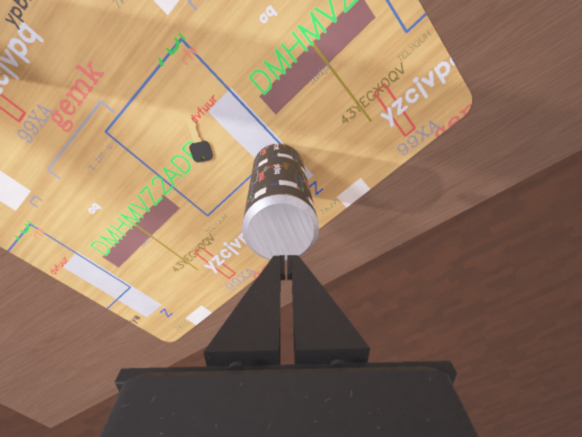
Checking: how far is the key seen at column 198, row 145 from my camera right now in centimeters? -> 30.7 cm
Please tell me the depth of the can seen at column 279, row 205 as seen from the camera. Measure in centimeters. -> 19.8 cm
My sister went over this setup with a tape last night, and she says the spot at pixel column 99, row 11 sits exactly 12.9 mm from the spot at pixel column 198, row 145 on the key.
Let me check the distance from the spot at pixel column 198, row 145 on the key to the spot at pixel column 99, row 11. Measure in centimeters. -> That 12.9 mm doesn't fit this picture. I'd estimate 12.9 cm.
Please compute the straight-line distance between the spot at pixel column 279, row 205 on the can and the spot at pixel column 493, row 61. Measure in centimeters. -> 25.7 cm
